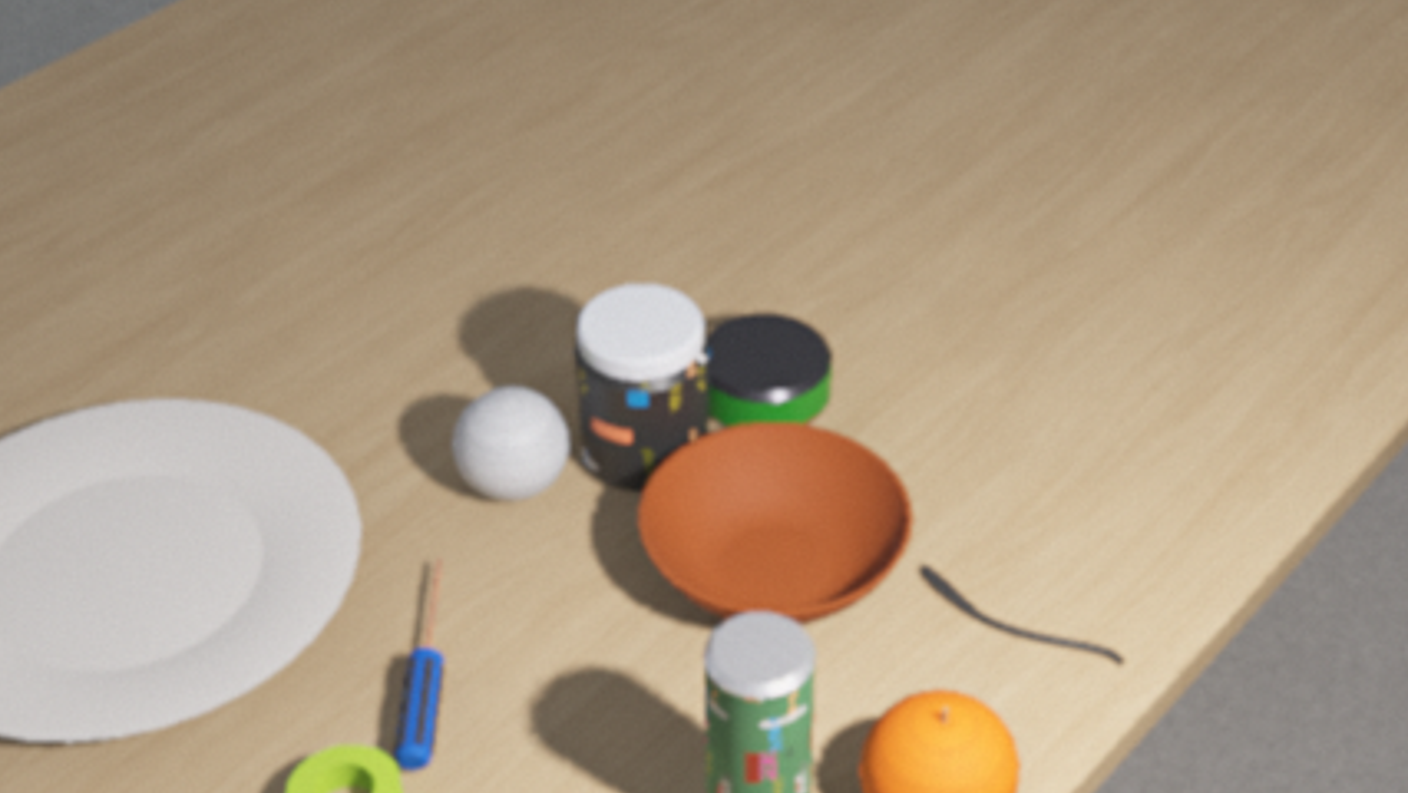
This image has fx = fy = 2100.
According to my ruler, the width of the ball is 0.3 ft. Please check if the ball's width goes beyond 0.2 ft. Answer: yes
